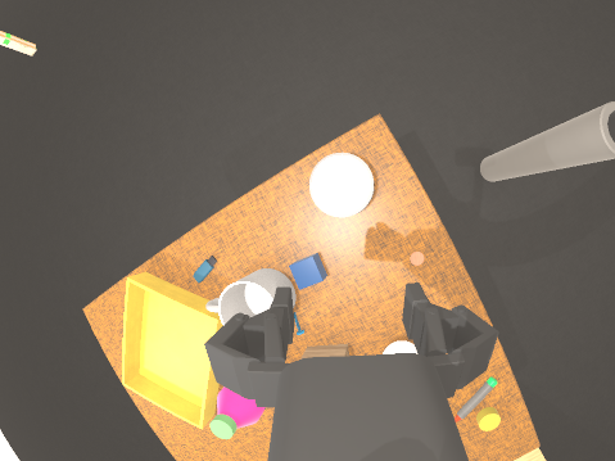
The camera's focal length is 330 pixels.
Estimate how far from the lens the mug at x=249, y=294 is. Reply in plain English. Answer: The mug at x=249, y=294 is at a depth of 49.8 centimetres.
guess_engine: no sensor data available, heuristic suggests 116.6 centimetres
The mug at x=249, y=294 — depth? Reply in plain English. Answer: The depth of the mug at x=249, y=294 is 49.8 centimetres.
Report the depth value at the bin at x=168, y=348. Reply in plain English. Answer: The camera is separated from the bin at x=168, y=348 by 54.7 centimetres.
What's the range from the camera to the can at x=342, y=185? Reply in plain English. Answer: The camera is separated from the can at x=342, y=185 by 42.3 centimetres.
